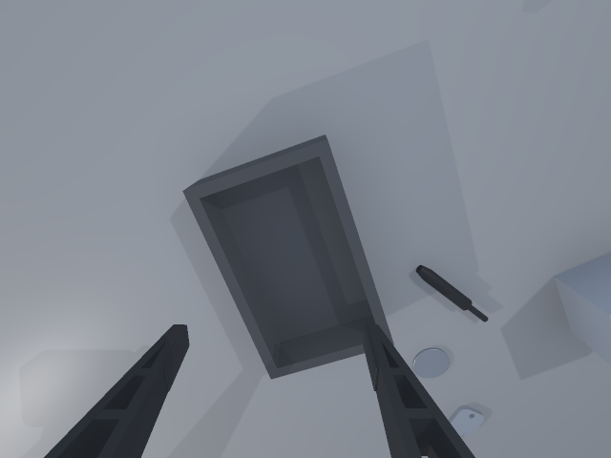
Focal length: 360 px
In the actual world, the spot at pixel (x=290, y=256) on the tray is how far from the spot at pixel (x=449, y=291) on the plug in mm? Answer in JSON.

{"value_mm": 101}

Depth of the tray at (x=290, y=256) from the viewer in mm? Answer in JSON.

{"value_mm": 226}

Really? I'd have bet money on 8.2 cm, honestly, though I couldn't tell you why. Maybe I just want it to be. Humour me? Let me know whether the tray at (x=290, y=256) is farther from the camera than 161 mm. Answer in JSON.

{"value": true}

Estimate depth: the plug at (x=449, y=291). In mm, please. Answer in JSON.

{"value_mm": 227}

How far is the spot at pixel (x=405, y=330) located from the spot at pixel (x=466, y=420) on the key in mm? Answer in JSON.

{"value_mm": 89}

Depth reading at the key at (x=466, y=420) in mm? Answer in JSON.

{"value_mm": 266}

